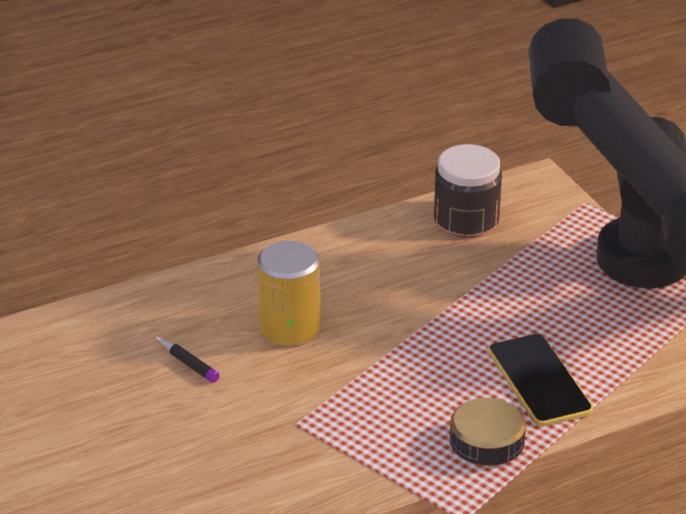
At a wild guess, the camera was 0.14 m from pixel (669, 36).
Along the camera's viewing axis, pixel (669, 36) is 4.76 m out.
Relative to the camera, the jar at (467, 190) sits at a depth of 2.5 m.
